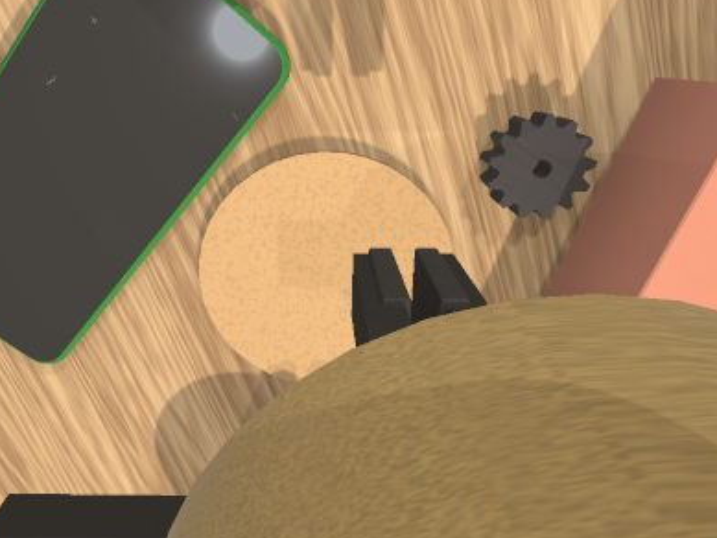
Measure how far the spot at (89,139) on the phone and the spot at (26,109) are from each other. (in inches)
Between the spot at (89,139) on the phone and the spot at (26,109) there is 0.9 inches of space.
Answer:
0.9
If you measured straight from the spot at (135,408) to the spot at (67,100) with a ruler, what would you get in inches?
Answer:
5.3
